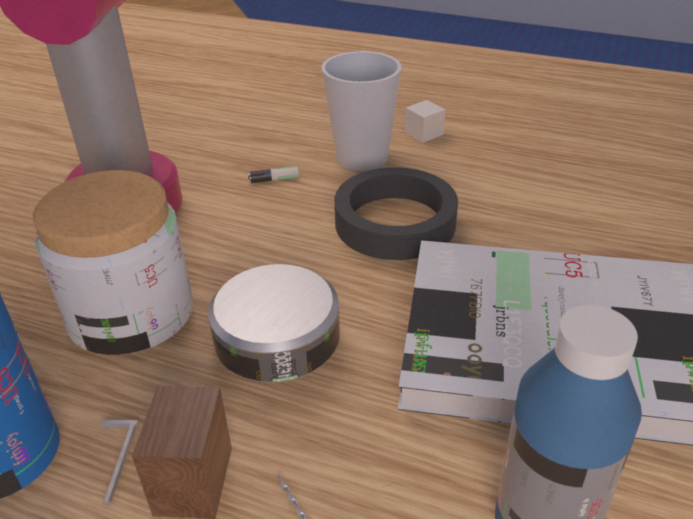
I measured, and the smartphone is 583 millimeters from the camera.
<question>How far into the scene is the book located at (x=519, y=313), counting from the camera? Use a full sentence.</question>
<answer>Relative to the camera, the book located at (x=519, y=313) sits at a depth of 461 millimeters.</answer>
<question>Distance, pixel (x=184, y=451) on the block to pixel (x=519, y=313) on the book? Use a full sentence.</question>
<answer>From pixel (x=184, y=451) on the block to pixel (x=519, y=313) on the book it is 234 millimeters.</answer>
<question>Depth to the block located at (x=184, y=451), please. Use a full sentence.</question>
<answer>In camera coordinates, the block located at (x=184, y=451) has a depth of 342 millimeters.</answer>
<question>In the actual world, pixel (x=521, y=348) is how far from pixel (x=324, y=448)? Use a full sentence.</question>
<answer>From pixel (x=521, y=348) to pixel (x=324, y=448) it is 137 millimeters.</answer>
